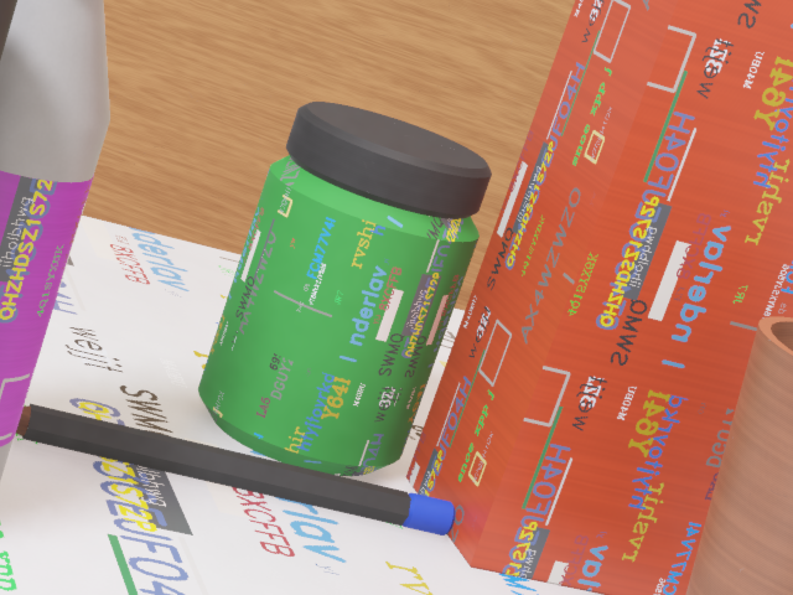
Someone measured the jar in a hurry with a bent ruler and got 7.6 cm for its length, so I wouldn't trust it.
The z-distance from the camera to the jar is 59 cm.
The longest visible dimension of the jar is 10.5 cm.
